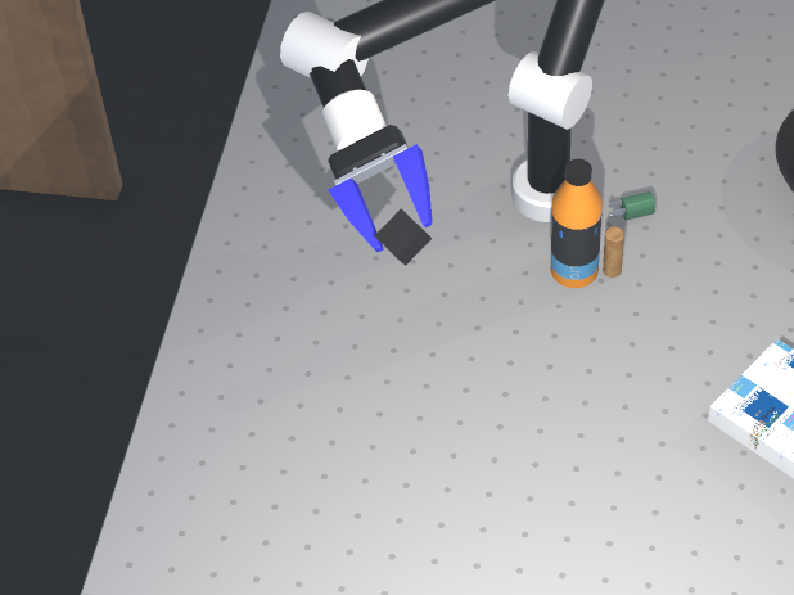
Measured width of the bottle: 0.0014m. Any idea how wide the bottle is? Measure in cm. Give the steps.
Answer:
0.0014m can't be right, so I'll go by the picture.
Distance from the camera: about 211.1 cm
Endpoints: (551, 222), (600, 224)
Size in pixels = sqrt((600 - 551)^2 + (224 - 222)^2) = 49 px
Focal length: about 1860 px
Real size = distance from the camera * size in pixels / focal length = 211.1 * 49 / 1860 = 5.6 cm
